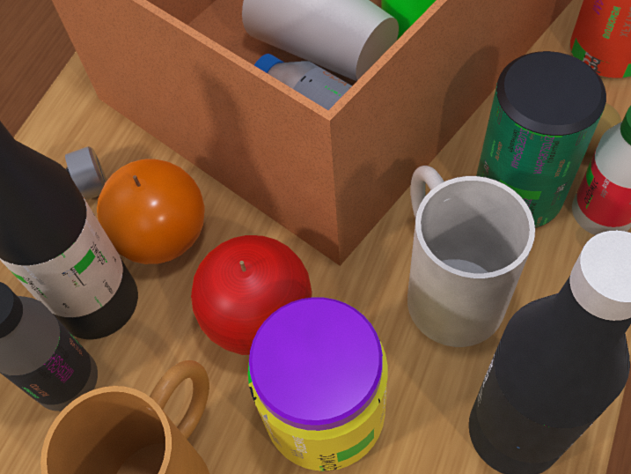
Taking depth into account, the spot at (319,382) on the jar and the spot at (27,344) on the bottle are 0.17 m apart.
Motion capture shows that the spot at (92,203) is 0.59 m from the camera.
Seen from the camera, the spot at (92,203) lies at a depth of 0.59 m.
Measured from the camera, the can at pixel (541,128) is 0.45 m away.
